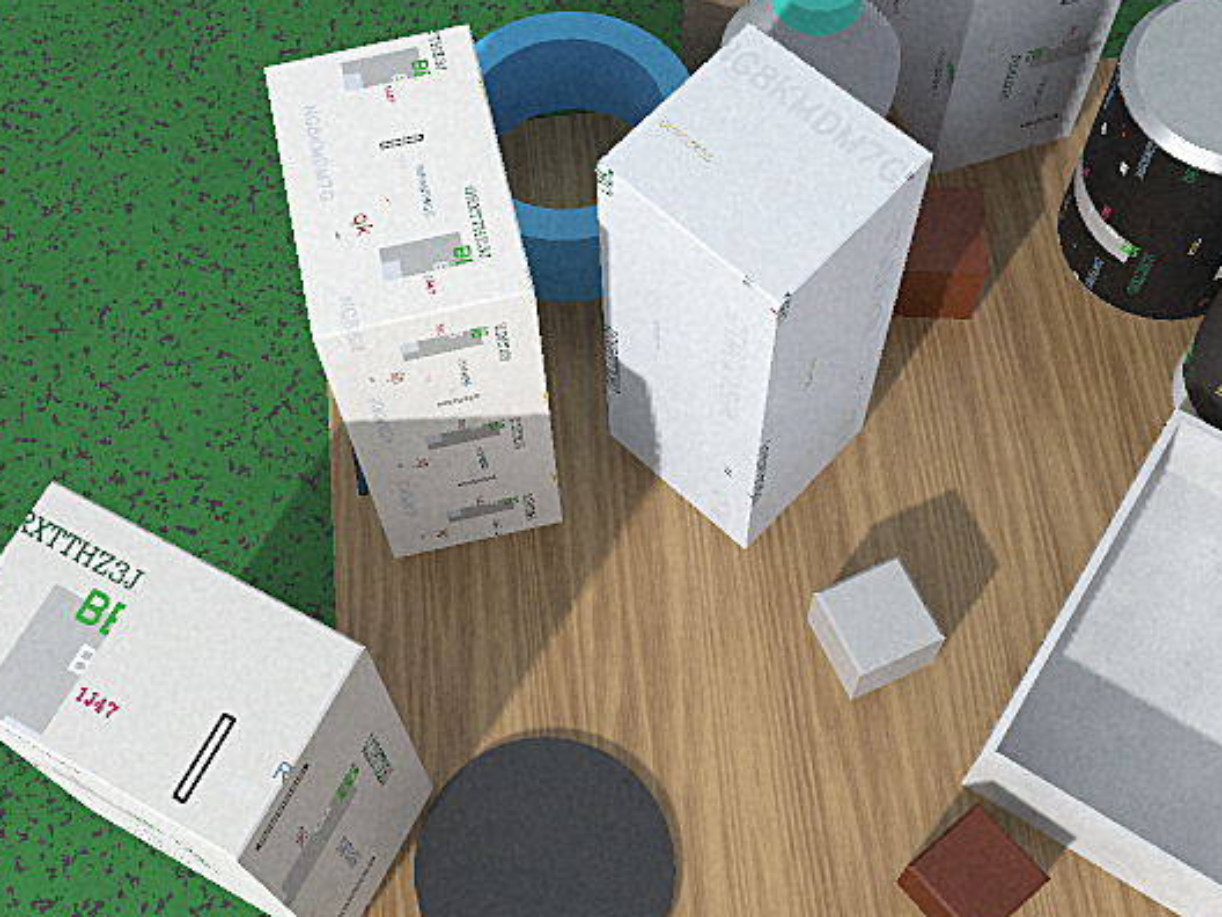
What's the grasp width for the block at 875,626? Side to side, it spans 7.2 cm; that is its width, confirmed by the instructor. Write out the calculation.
True size = 7.2 cm (from the question)
Answer: 7.2 cm
